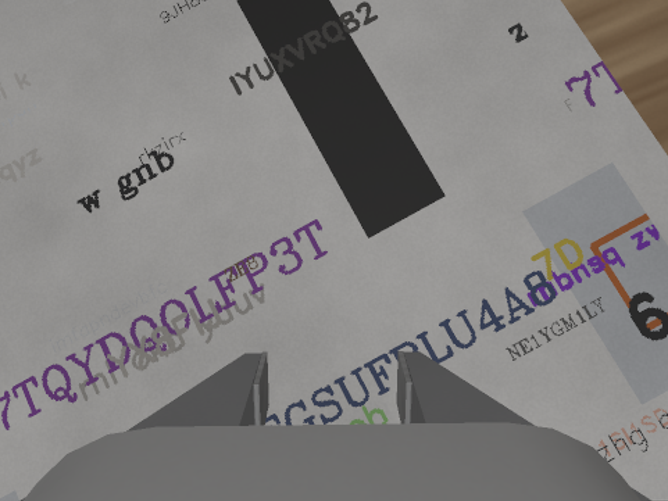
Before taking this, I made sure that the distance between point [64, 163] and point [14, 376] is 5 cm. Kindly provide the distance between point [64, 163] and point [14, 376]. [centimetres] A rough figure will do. The vector from point [64, 163] to point [14, 376] has a length of 5 cm.
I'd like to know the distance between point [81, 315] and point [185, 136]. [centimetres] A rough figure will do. The Euclidean distance from point [81, 315] to point [185, 136] measures 5 cm.
